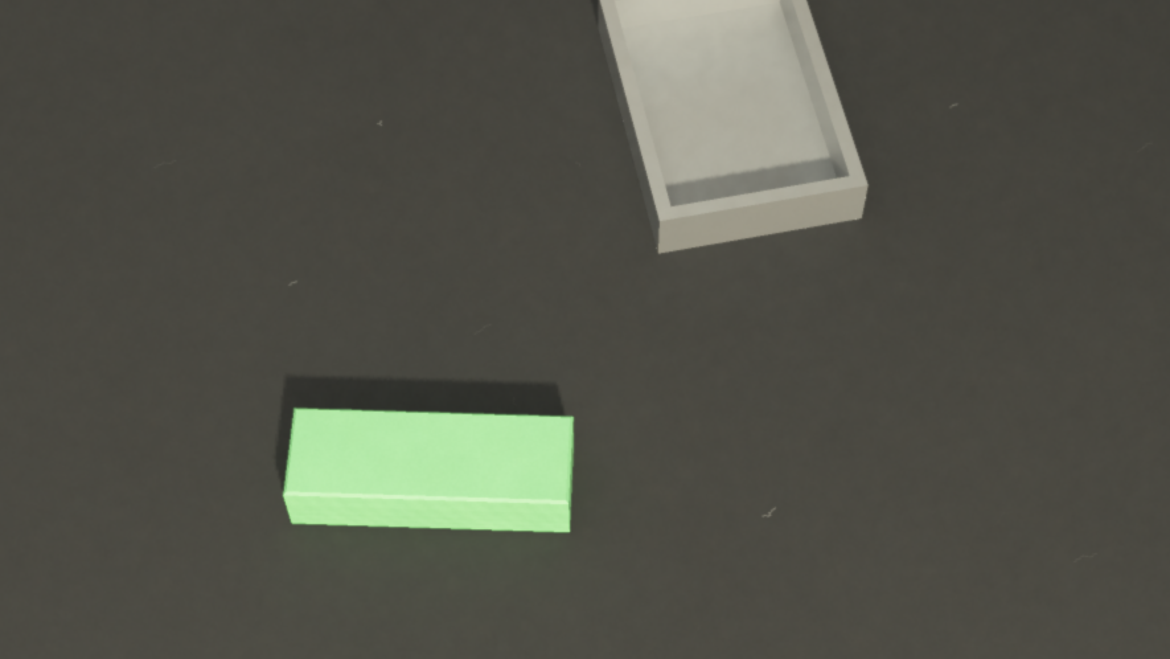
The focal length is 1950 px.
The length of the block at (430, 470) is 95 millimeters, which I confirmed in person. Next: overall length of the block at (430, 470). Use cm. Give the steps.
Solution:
True span: about 9.5 cm, as given
So the length is 9.5 cm.
